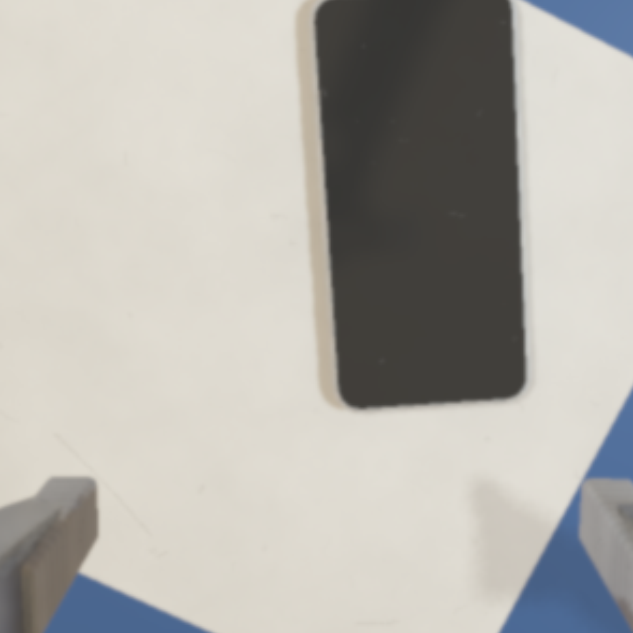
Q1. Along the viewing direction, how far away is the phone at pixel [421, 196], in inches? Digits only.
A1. 12.1

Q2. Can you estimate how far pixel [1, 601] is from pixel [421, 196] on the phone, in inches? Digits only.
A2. 9.2

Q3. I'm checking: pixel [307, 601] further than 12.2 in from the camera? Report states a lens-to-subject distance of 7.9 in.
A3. Nope.

